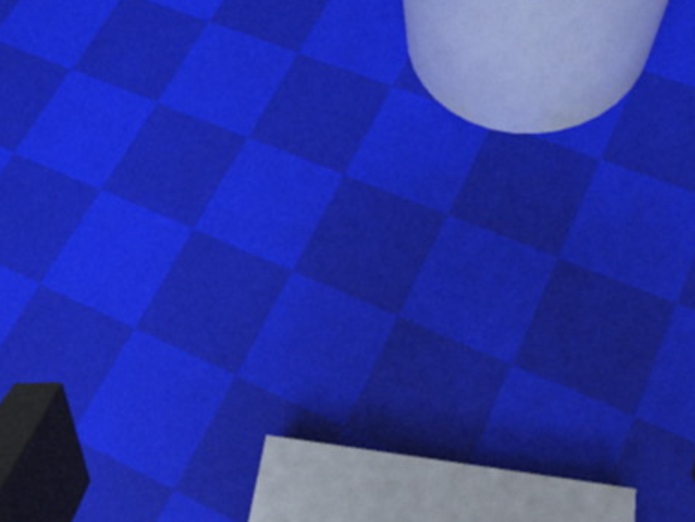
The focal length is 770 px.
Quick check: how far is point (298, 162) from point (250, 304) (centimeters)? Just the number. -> 4.9
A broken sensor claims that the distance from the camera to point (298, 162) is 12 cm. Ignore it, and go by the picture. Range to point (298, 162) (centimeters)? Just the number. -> 24.8
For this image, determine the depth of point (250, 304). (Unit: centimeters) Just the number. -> 23.1
